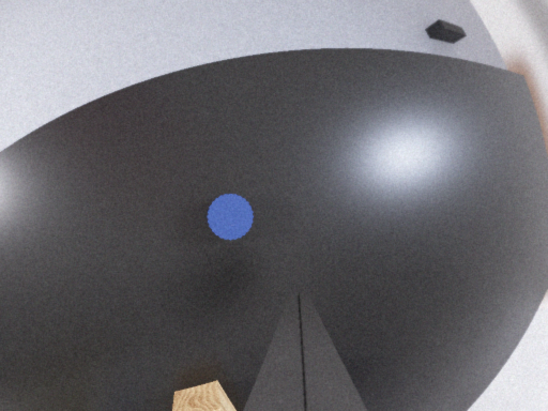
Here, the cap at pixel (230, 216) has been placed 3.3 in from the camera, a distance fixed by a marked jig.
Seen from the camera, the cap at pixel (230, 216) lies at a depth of 3.3 in.
